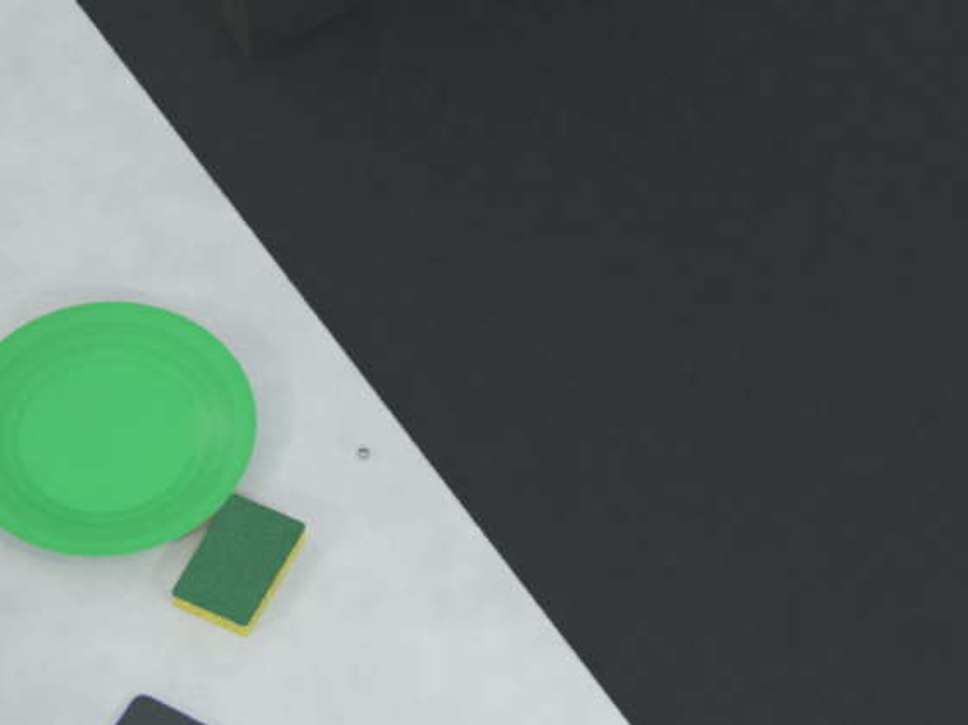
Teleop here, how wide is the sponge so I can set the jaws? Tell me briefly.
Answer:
Approximately 7 cm.
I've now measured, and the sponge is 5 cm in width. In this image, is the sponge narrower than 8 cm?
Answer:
yes
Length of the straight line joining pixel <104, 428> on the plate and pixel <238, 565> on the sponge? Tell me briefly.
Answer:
I get 13 cm.
